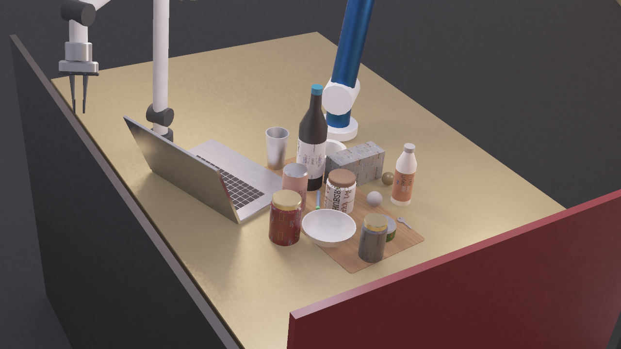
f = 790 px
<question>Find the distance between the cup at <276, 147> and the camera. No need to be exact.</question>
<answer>7 ft.</answer>
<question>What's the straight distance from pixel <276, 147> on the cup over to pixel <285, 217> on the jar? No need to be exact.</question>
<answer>1 ft.</answer>
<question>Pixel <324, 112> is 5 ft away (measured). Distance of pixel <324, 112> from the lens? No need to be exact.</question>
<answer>5 ft.</answer>
